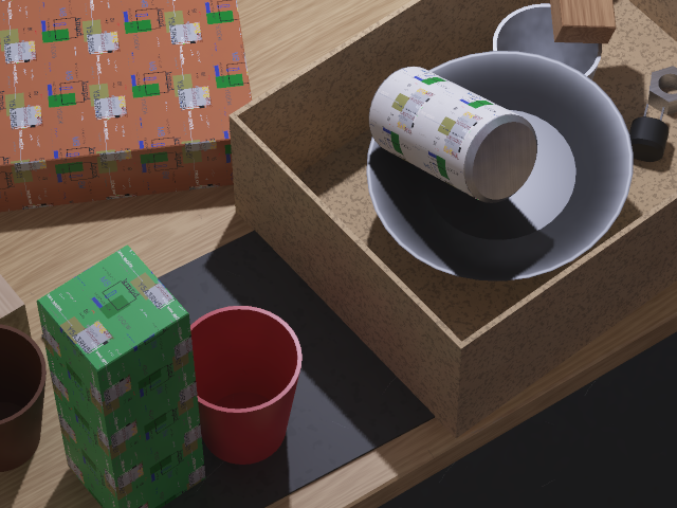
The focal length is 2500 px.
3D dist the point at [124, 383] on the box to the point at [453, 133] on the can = 0.31 m
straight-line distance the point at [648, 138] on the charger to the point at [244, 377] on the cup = 0.37 m
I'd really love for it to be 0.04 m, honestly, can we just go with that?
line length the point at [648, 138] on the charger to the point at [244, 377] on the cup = 0.37 m
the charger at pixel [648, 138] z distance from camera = 1.92 m
